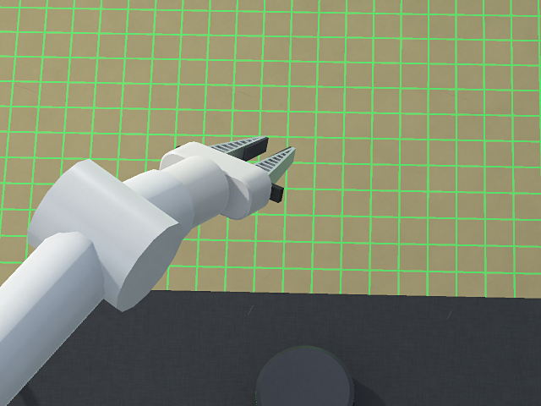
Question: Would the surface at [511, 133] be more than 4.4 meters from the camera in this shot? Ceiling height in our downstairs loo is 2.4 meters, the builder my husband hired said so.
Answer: Nope

